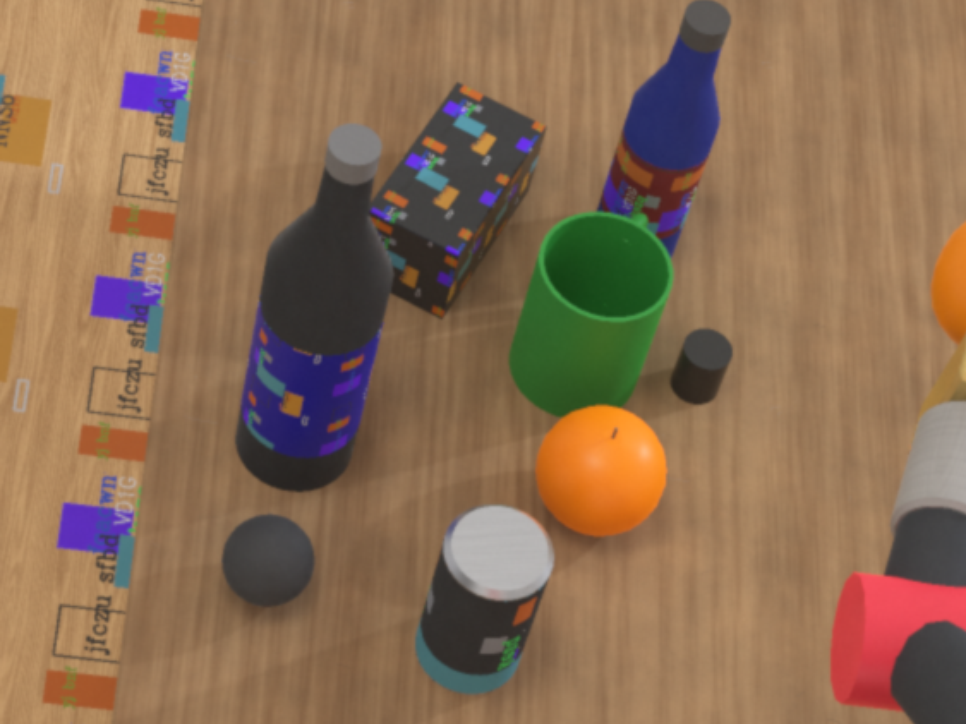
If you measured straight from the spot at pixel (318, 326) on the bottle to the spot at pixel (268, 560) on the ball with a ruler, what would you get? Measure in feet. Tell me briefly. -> Roughly 0.5 feet in a straight line.
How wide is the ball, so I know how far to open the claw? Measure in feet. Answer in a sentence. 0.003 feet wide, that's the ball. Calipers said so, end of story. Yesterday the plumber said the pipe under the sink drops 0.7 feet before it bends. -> That 0.003 feet doesn't fit this picture. I'd estimate 0.2 feet.
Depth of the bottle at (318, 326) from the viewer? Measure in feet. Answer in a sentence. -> It's about 5.5 feet away.
